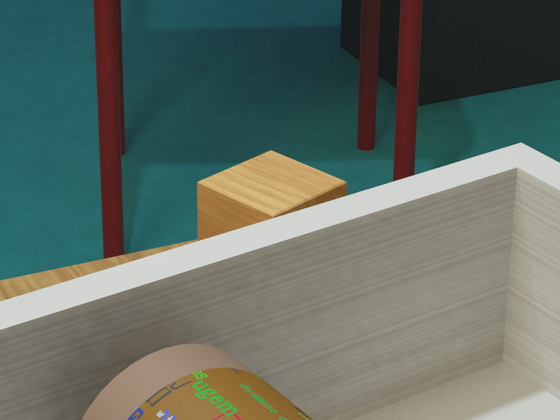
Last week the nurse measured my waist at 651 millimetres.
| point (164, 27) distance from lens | 3173 millimetres |
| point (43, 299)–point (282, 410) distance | 76 millimetres |
